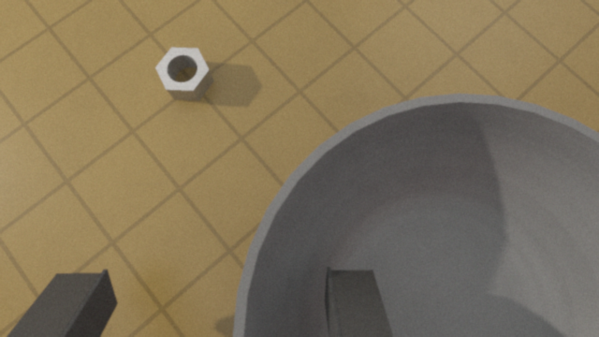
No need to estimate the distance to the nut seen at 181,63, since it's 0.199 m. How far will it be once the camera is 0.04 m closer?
0.159 m.
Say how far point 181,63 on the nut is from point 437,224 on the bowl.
0.164 m.
